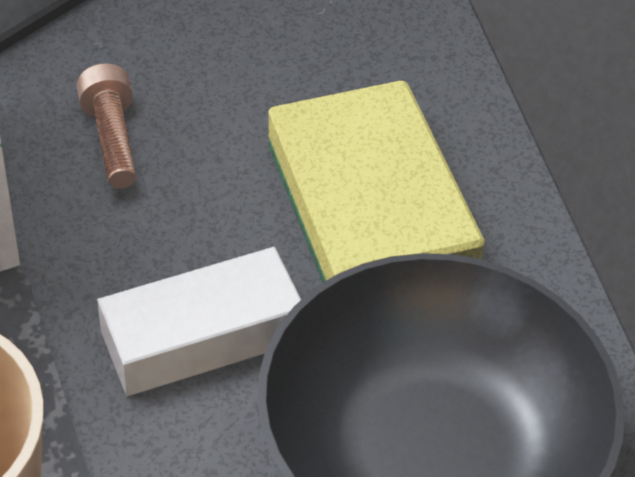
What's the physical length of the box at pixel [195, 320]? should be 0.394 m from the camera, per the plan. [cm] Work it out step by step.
Distance from the camera ≈ 64.5 cm
Edges: (108, 349), (296, 290)
Size in the image = √((296 - 108)² + (349 - 290)²) = 197 px
Focal length ≈ 1710 px
Actual size = distance from the camera · size in the image / focal length = 64.5 · 197 / 1710 = 7.4 cm
